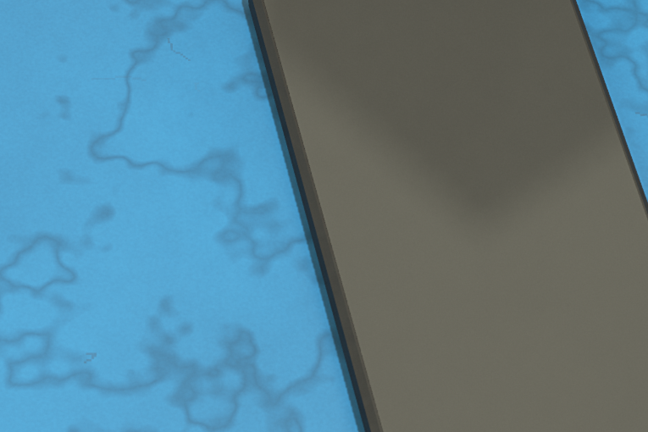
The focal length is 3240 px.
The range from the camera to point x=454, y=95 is 27.7 inches.
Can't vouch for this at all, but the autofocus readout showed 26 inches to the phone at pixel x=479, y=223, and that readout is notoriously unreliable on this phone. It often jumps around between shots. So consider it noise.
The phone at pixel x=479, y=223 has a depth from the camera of 26.9 inches.
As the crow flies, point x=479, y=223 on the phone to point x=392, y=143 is 1.1 inches.
